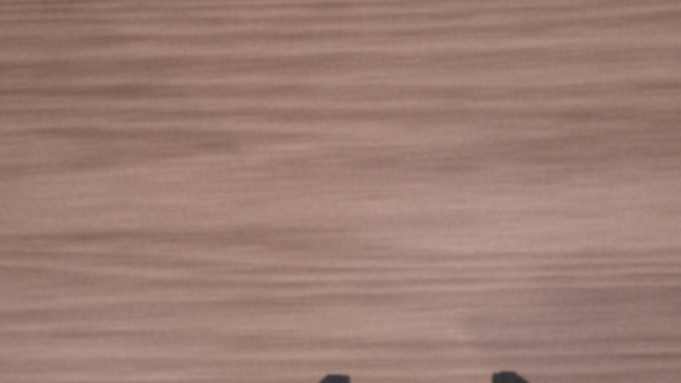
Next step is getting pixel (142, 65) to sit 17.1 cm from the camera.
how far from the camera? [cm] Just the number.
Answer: 20.5
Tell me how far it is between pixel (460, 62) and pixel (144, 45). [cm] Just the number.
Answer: 12.5
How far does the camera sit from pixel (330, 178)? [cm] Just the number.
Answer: 18.5
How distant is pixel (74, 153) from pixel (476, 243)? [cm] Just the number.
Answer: 15.6
